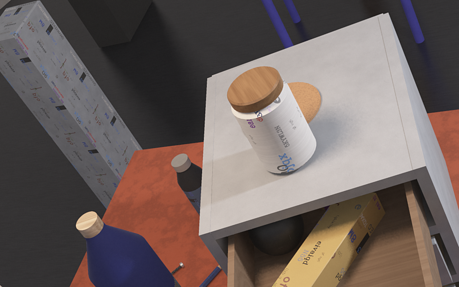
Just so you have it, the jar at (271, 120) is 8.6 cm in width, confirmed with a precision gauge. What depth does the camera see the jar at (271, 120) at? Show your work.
True size ≈ 8.6 cm (from the question)
Edges: (245, 133), (298, 106)
Size in the image = √((298 − 245)² + (133 − 106)²) = 59 px
Focal length ≈ 840 px
Depth = focal length × true size ÷ size in the image = 840 × 8.6 ÷ 59 = 122.4 cm
